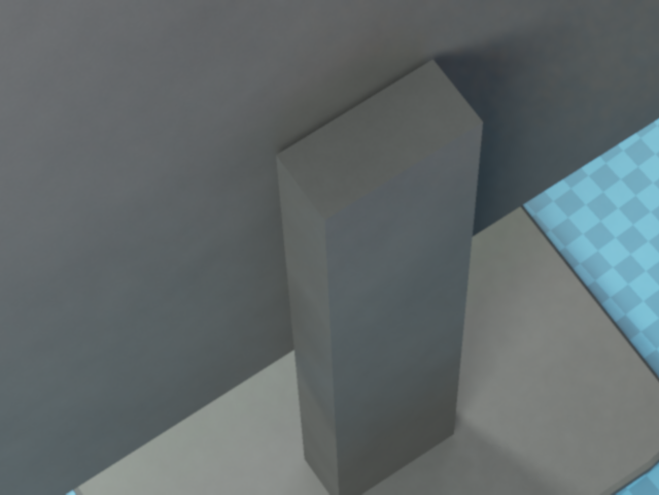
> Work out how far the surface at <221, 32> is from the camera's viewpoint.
The depth is 567 mm.
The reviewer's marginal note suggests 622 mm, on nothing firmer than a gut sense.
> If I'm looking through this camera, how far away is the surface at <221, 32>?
It's about 567 mm away.
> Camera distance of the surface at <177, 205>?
That's 634 mm.
